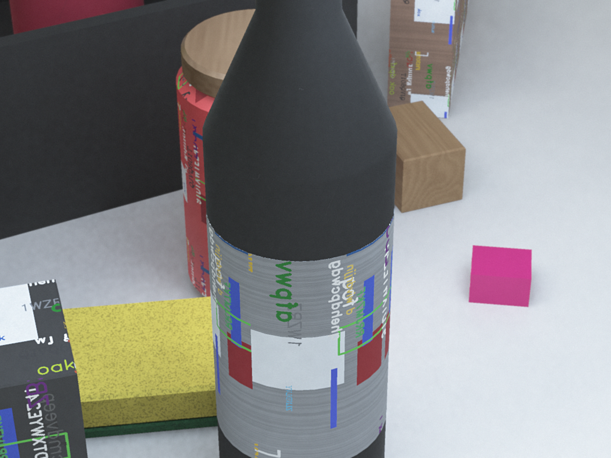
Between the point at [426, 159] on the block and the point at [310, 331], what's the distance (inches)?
About 10.8 in.
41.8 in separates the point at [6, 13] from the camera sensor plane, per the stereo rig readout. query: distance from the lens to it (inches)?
41.8 in.
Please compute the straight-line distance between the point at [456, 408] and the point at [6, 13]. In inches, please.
About 20.6 in.
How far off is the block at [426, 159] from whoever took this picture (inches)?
About 32.8 in.
